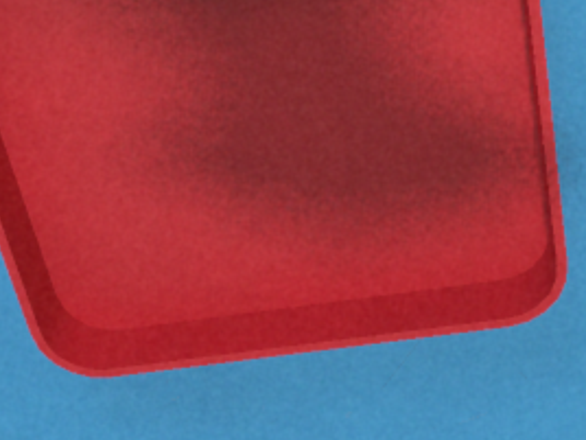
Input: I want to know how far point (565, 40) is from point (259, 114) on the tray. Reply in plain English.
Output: It comes to 0.11 m.
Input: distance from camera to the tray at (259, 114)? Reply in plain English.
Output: Depth: 0.442 m.
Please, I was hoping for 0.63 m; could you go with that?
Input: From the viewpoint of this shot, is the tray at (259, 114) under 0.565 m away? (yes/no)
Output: yes
